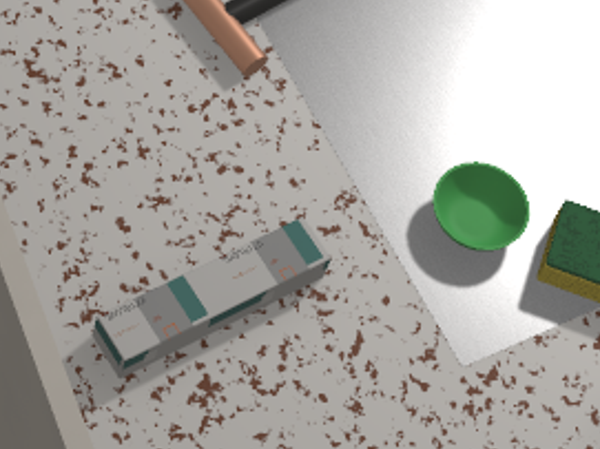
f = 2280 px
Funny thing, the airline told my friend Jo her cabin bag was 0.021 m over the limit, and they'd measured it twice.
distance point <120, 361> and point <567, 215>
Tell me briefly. 0.42 m
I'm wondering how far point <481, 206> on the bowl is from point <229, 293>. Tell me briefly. ~0.26 m
